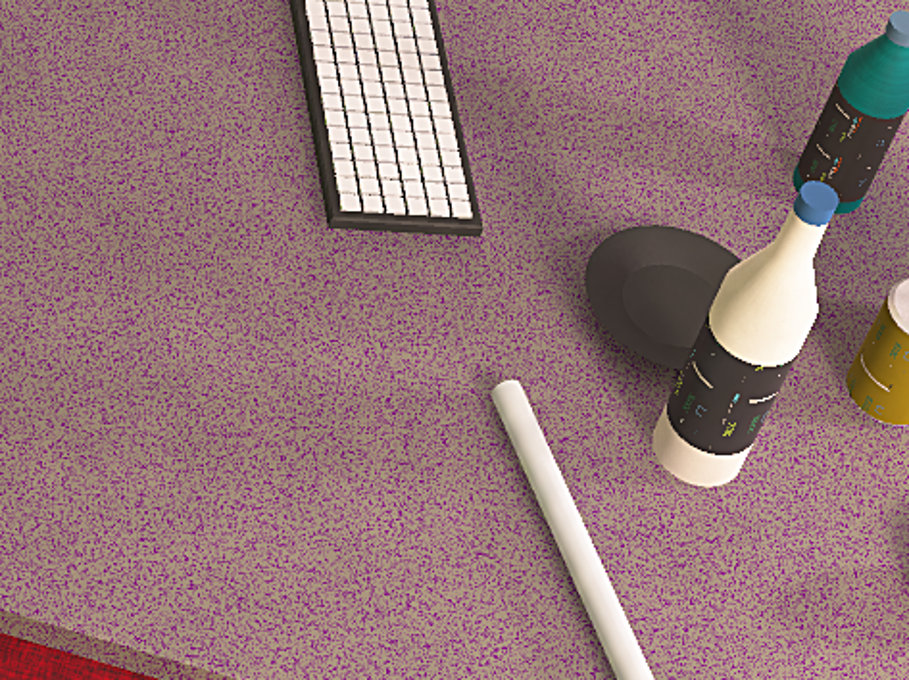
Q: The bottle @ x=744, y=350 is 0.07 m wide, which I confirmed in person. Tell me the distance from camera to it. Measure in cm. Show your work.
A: Physical size = 7.0 cm (from the question)
Endpoints: (709, 309), (796, 353)
Size in the image = √((796 - 709)² + (353 - 309)²) = 97 px
Focal length ≈ 3300 px
Distance from the camera = focal length × physical size / size in the image = 3300 × 7.0 / 97 = 238.1 cm
